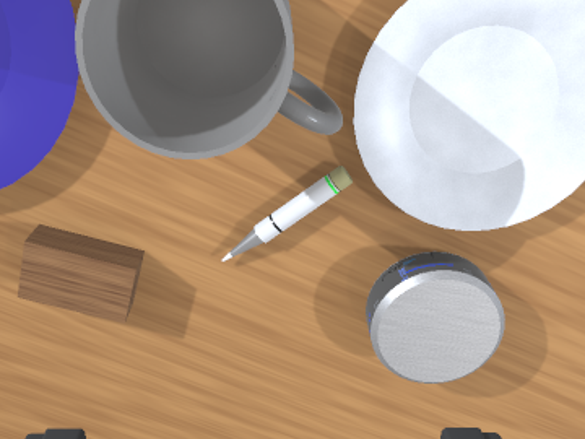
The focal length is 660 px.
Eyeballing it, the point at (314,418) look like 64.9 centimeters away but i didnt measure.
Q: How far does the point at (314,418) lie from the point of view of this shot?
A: 48.6 centimeters
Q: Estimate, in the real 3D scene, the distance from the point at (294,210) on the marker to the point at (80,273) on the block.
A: 14 centimeters
